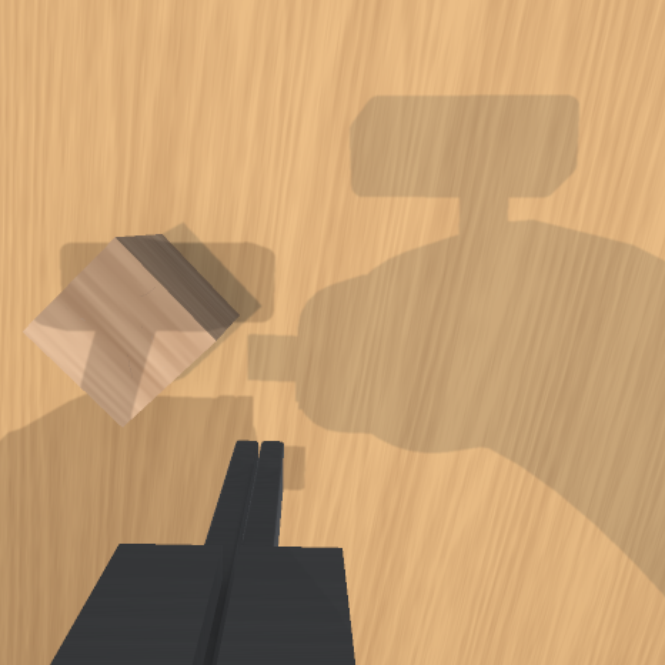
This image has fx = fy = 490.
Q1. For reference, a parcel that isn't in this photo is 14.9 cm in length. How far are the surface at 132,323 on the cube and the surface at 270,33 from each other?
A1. ~10.1 cm.

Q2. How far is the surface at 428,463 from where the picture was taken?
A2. ~18.7 cm.

